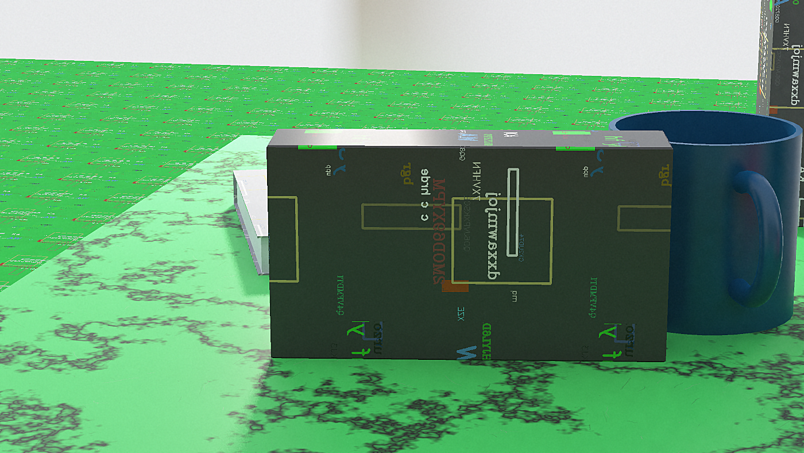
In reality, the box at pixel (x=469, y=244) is 4 inches wide.
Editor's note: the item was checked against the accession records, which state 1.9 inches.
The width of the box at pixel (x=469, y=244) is 1.9 inches.
